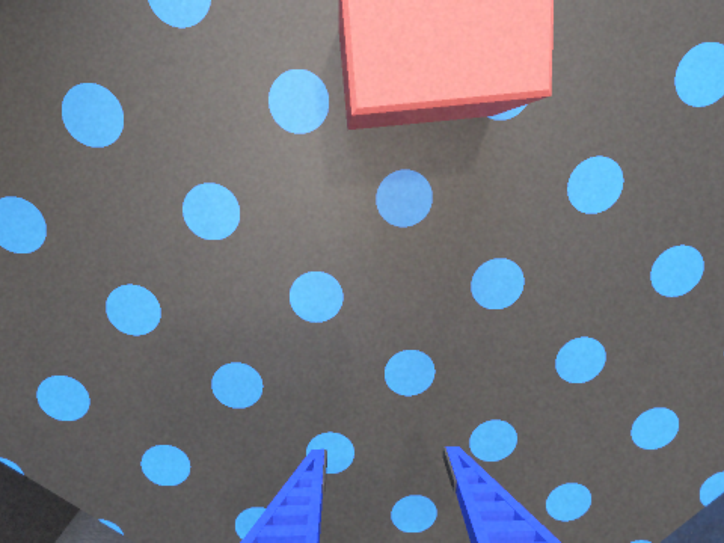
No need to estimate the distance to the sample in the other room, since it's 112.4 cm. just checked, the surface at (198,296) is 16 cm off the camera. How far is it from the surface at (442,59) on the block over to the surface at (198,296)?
~12.2 cm.
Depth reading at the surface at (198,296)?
16 cm.
